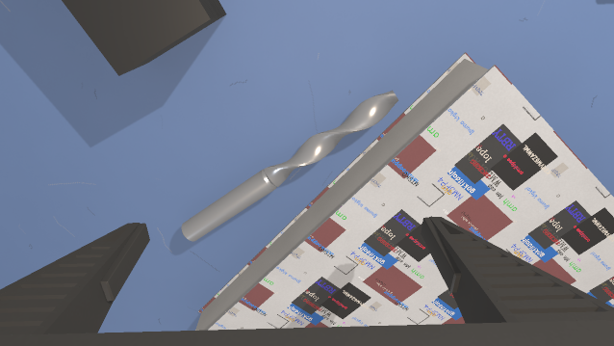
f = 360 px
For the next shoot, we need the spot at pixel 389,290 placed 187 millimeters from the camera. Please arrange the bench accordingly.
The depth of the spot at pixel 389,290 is 180 millimeters.
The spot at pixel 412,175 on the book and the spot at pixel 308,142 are 50 millimeters apart.
